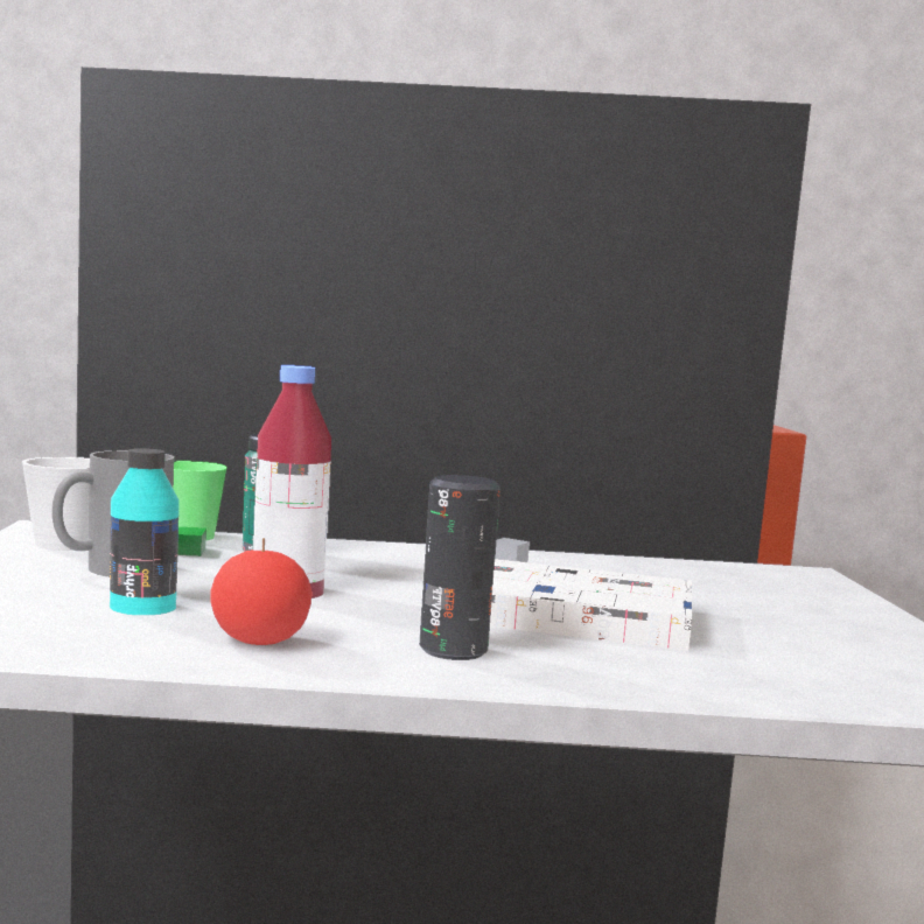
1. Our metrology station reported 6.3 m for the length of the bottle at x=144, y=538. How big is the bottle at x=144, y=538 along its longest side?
6.3 m can't be right. It looks like about 0.135 m.
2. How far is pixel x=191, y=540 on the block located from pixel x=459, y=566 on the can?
Approximately 0.408 m.
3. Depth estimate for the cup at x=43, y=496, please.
Its depth is about 1.176 m.
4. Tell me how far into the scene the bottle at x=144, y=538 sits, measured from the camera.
The camera is 0.953 m from the bottle at x=144, y=538.
